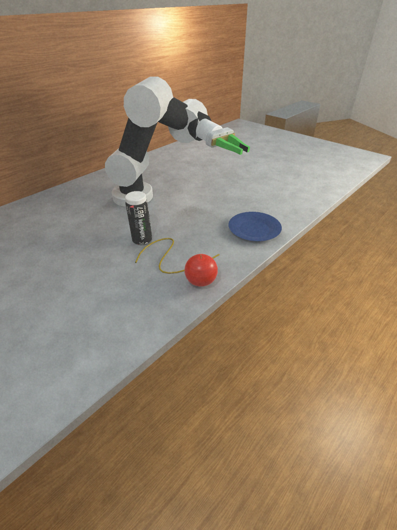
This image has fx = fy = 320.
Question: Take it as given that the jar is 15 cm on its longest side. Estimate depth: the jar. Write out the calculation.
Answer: True span = 15.0 cm, as given
Opposite edges: (135, 191), (142, 244)
Span in the image = √((142 - 135)² + (244 - 191)²) = 53 px
Depth = focal length × true span / span in the image = 320 × 15.0 / 53 = 90.6 cm
